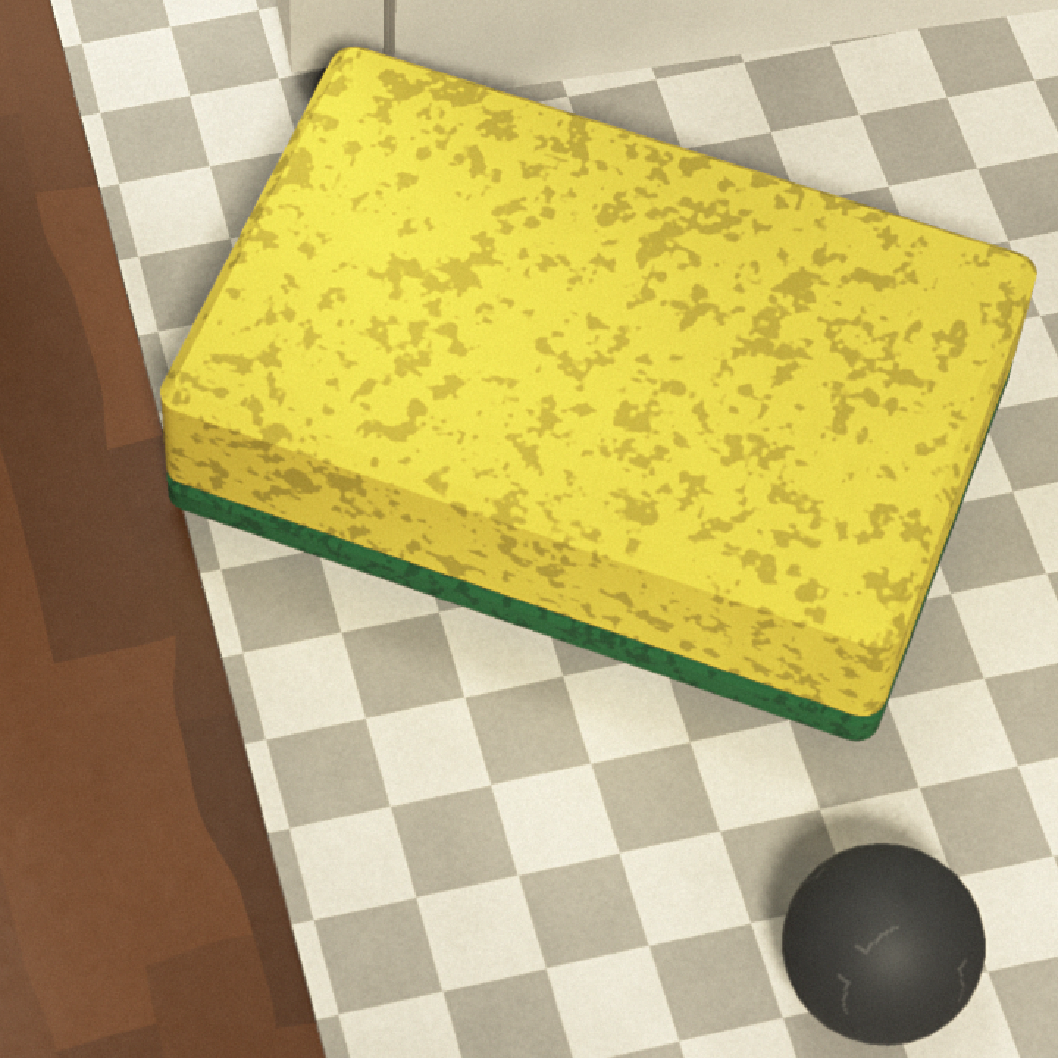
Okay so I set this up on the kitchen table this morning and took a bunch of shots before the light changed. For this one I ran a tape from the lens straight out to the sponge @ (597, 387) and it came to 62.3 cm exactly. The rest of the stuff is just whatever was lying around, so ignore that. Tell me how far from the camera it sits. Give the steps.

Depth: about 62.3 cm (from the question)
No estimate is needed, so the answer is 62.3 cm.
